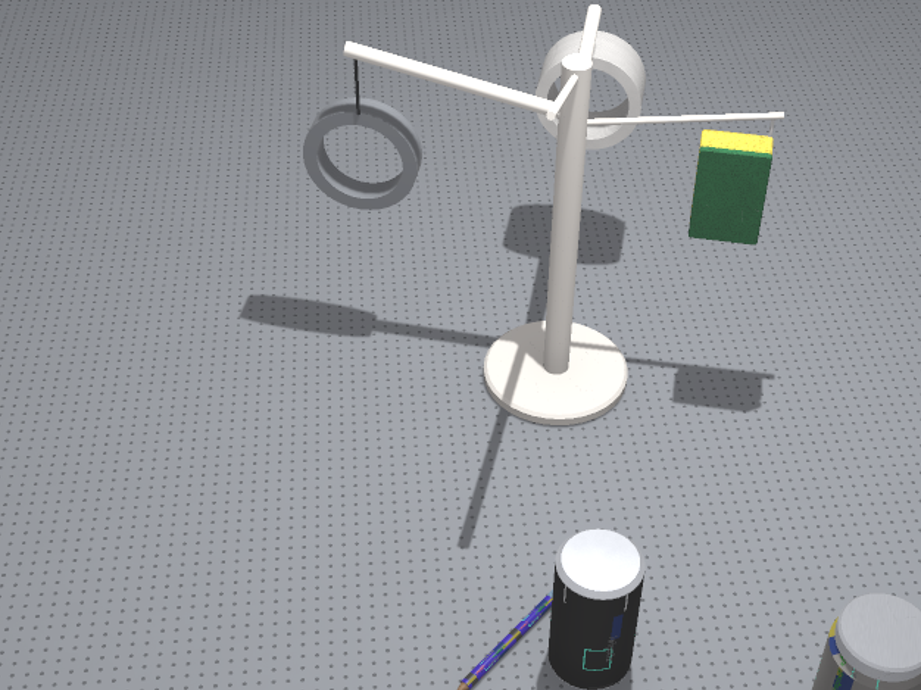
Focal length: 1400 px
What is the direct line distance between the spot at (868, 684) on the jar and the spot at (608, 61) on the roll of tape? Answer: I'd say 0.595 meters.
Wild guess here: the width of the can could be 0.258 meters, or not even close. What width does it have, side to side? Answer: 0.063 meters, roughly.
